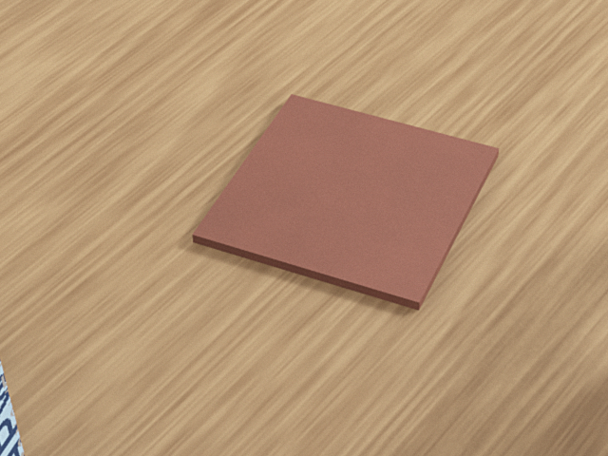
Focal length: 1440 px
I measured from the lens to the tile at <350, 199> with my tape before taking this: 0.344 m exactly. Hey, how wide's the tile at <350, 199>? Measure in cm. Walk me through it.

Depth = 34.4 cm (from the question)
Edges: (242, 164), (459, 229)
Size in the image = √((459 − 242)² + (229 − 164)²) = 227 px
Actual size = depth × size in the image ÷ focal length = 34.4 × 227 ÷ 1440 = 5.4 cm
